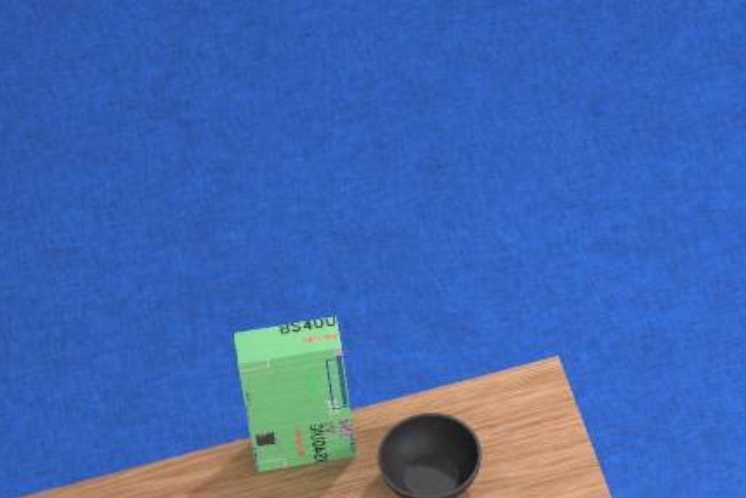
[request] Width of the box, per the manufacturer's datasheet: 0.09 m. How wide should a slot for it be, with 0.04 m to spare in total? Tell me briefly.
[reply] That would be 0.13 m.
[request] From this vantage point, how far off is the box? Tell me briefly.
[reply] The depth is 3.33 m.
